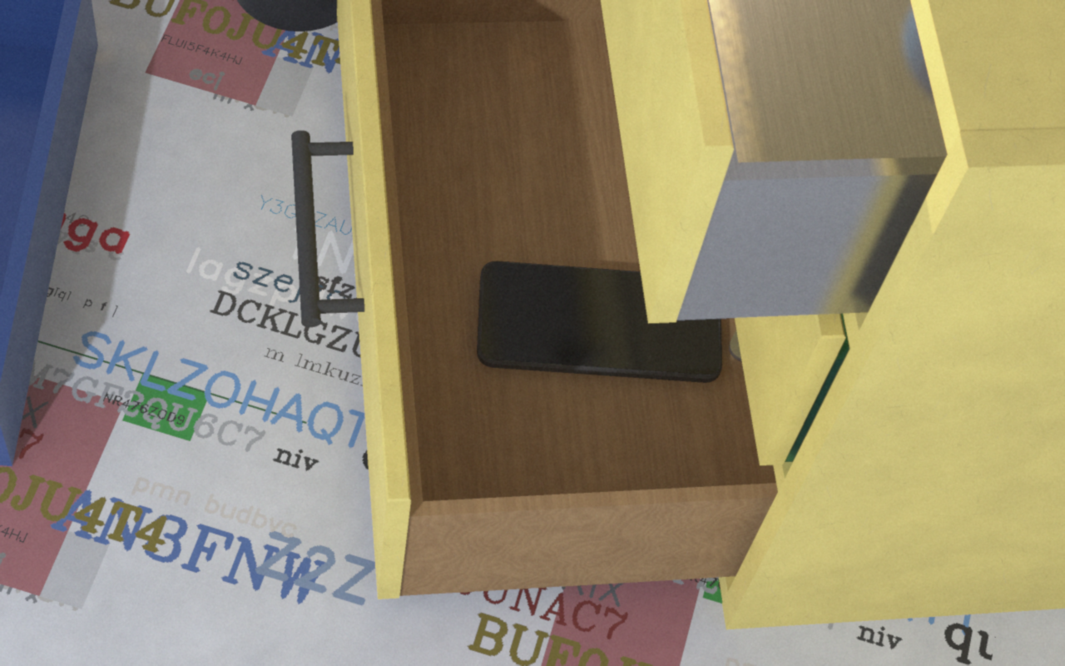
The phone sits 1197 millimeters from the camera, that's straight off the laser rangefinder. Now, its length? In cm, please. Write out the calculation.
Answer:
Depth ≈ 119.7 cm (from the question)
Opposite edges: (478, 313), (720, 330)
Size in pixels = √((720 - 478)² + (330 - 313)²) = 243 px
Focal length ≈ 2000 px
Real size = depth · size in pixels / focal length = 119.7 · 243 / 2000 = 14.5 cm
